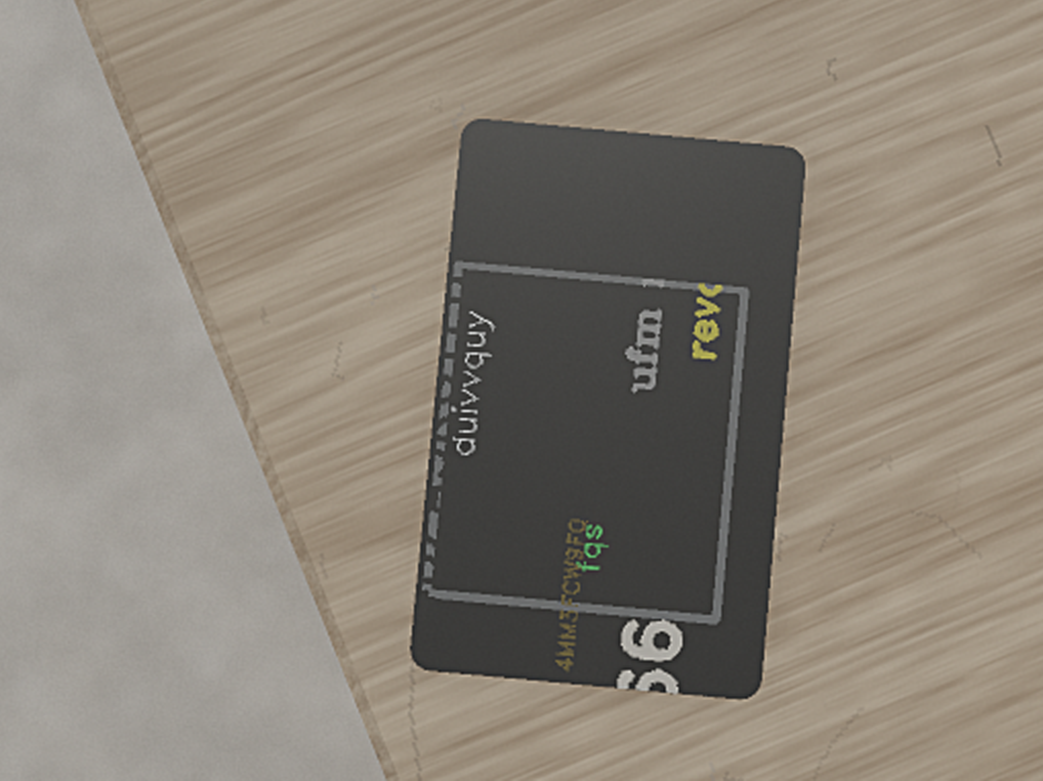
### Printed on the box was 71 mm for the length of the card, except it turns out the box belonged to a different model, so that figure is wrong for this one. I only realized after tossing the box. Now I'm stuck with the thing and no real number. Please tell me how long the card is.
Around 85 mm, longest side.

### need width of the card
Roughly 54 mm.

